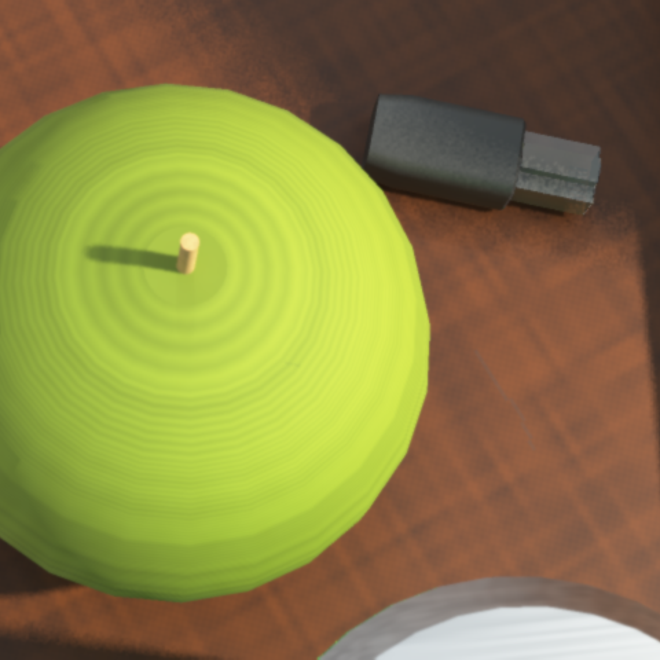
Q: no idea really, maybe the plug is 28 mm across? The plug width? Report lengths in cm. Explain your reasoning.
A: Depth ≈ 33.5 cm
Edge pixels: (473, 204), (492, 111)
Size in pixels = √((492 − 473)² + (204 − 111)²) = 95 px
Focal length ≈ 1790 px
Real size = depth × size in pixels ÷ focal length = 33.5 × 95 ÷ 1790 = 1.8 cm
